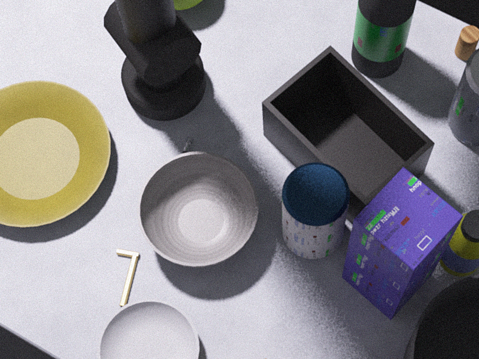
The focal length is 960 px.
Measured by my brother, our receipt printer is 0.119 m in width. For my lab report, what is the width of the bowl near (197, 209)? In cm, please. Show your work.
Distance from the camera: about 100.4 cm
Edges: (137, 209), (258, 209)
Span in pixels = 258 - 137 = 121 px
Actual span = distance from the camera * span in pixels / focal length = 100.4 * 121 / 960 = 12.7 cm
